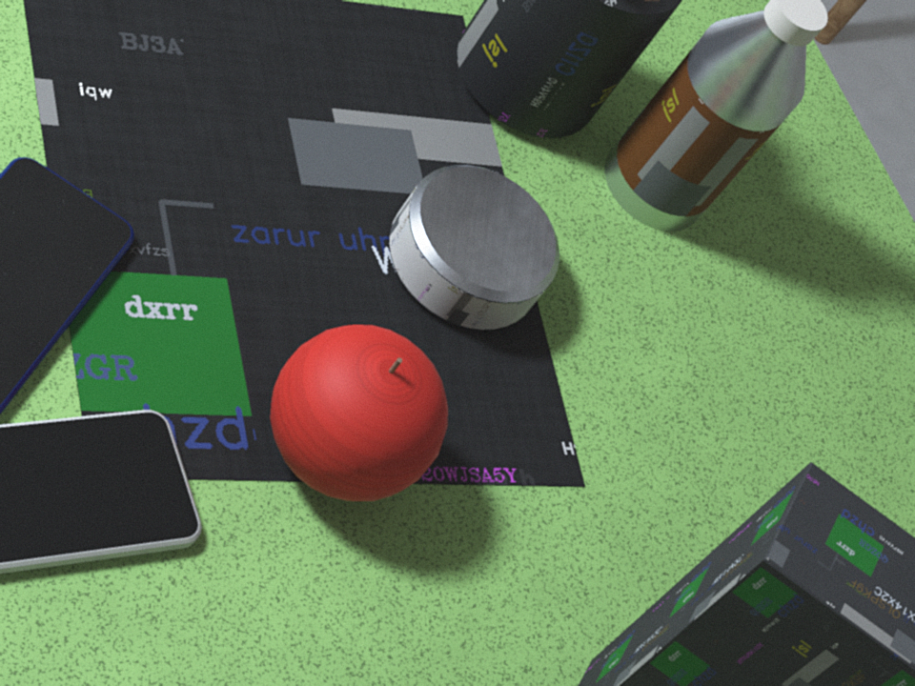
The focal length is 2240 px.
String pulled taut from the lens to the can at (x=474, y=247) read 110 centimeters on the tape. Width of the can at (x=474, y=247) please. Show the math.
Distance from the camera = 110.0 cm, as given
Endpoints: (409, 196), (537, 298)
Apparent size = sqrt((537 - 409)^2 + (298 - 196)^2) = 164 px
Physical size = distance from the camera * apparent size / focal length = 110.0 * 164 / 2240 = 8.1 cm
